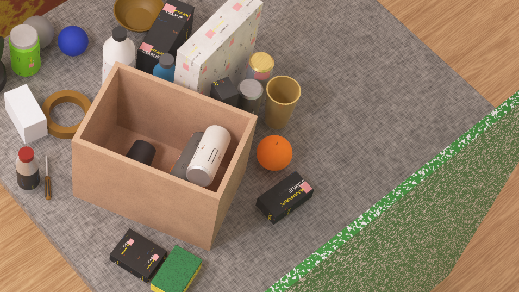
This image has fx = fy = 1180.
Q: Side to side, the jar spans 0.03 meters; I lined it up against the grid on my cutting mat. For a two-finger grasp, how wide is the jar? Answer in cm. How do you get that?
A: True span ≈ 3.0 cm (given)
So the width is 3.0 cm.
